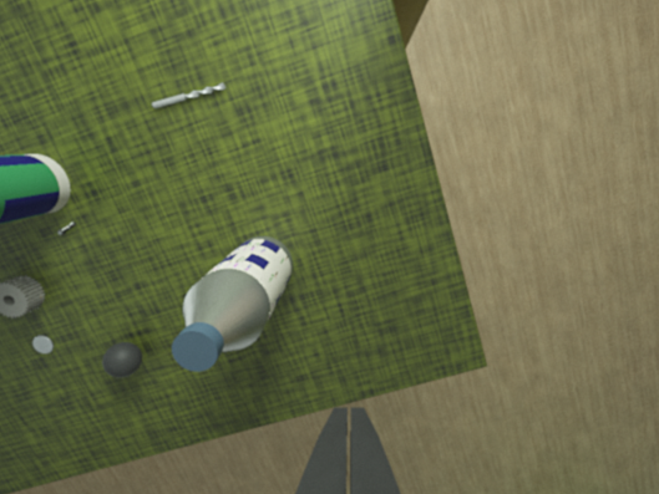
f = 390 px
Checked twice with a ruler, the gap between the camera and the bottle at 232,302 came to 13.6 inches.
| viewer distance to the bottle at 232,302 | 13.6 inches. |
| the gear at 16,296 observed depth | 20.9 inches. |
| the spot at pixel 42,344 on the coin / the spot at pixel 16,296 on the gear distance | 3.4 inches. |
